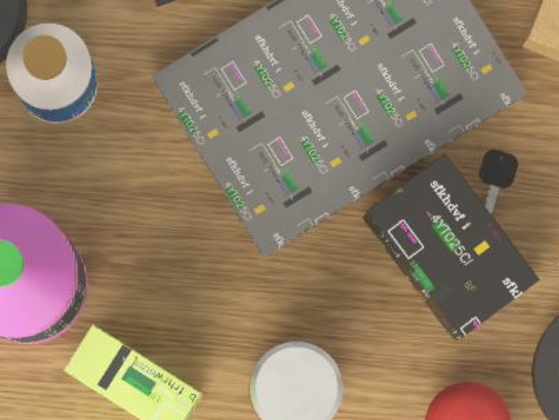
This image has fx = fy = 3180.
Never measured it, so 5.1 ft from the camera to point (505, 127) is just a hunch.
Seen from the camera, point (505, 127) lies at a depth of 7.8 ft.
